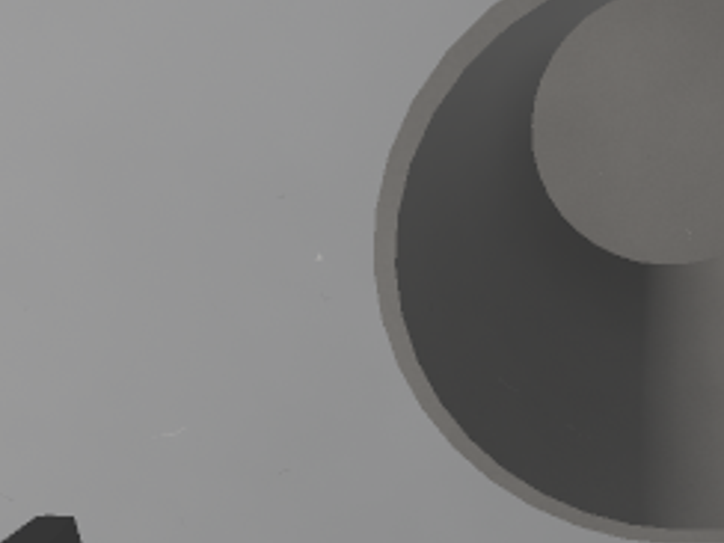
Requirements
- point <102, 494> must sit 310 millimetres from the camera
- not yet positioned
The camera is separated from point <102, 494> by 274 millimetres.
